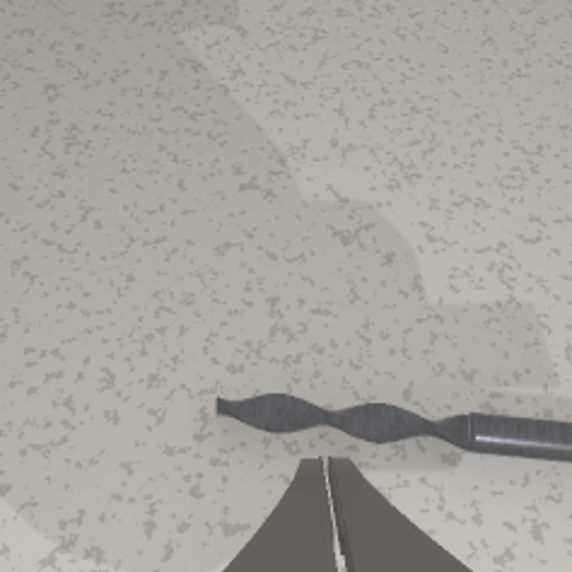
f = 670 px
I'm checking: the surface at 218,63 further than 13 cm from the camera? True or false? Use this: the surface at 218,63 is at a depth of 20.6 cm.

true

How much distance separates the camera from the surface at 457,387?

14.5 cm

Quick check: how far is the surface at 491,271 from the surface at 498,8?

10.9 cm

